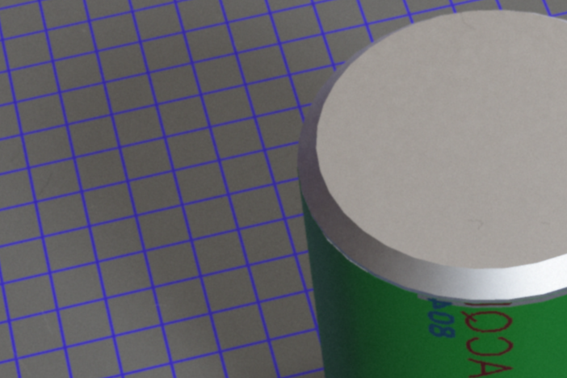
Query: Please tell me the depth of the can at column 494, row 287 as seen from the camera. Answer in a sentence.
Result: Along the camera's viewing axis, the can at column 494, row 287 is 42 cm out.
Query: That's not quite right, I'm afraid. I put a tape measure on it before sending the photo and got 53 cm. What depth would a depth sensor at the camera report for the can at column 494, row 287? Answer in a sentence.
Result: Along the camera's viewing axis, the can at column 494, row 287 is 53 cm out.
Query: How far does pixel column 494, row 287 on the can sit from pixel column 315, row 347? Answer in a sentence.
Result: From pixel column 494, row 287 on the can to pixel column 315, row 347 it is 17 cm.
